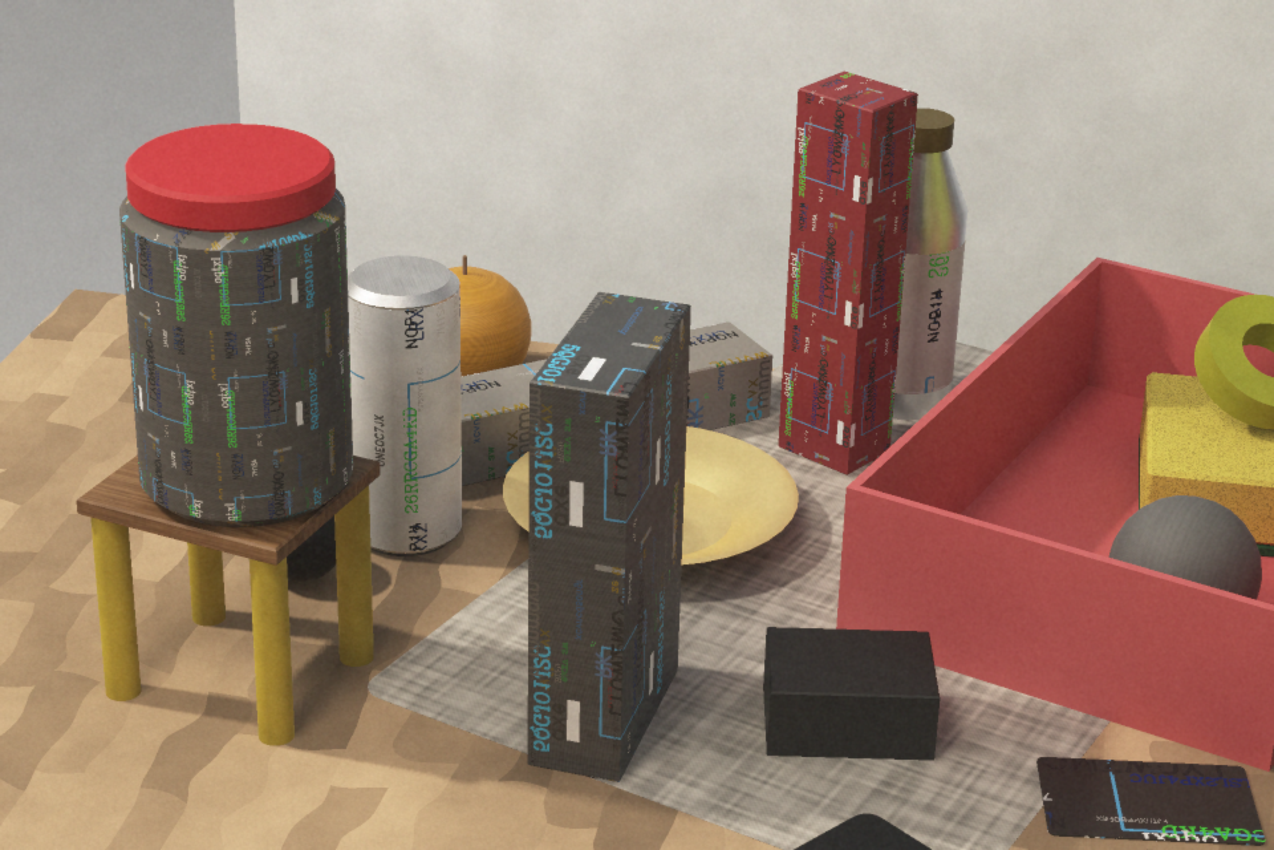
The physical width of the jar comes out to 8.5 cm.
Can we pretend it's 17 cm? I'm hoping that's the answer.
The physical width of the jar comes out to 8.5 cm.
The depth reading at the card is 103.2 cm.
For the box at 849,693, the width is 7.2 cm.
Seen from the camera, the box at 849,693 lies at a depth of 104.1 cm.
